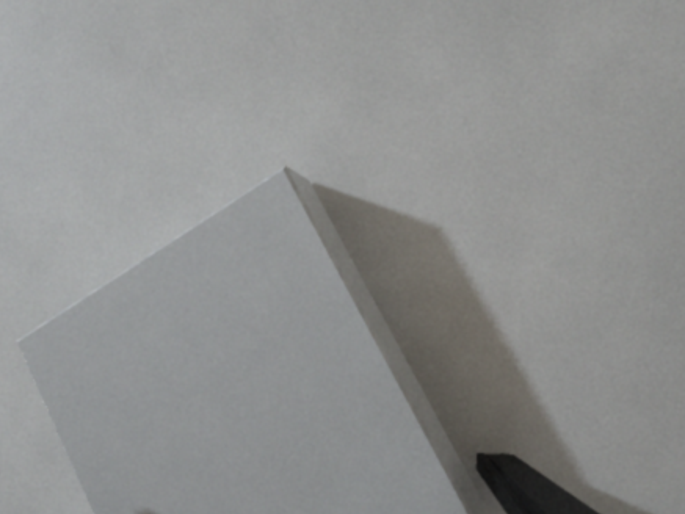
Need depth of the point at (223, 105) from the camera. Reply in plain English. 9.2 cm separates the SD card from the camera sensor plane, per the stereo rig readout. The point at (223, 105) sits about 14.8 cm away.
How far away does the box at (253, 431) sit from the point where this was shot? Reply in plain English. Close to 12.1 cm.
